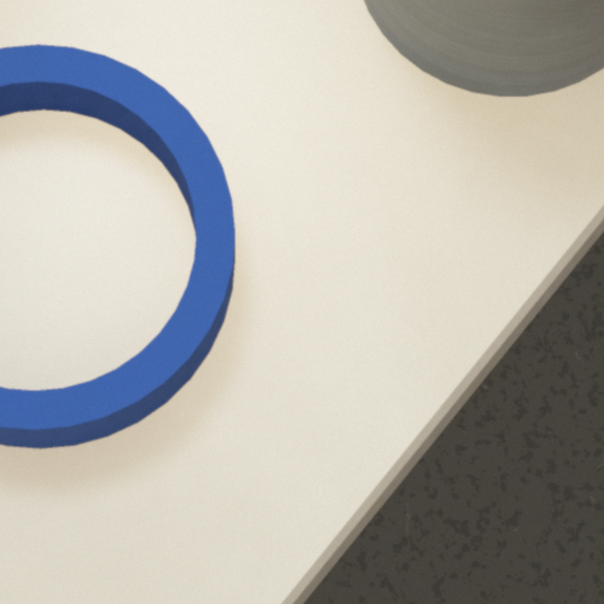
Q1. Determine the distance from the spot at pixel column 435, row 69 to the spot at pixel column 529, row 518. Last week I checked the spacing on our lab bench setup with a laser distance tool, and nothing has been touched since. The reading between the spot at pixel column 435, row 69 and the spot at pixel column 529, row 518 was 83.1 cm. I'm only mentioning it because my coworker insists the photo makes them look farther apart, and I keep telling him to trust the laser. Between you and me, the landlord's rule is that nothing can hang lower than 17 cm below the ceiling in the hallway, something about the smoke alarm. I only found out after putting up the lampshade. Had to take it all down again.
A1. 83.1 cm

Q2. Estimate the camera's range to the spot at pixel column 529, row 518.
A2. 175.2 cm

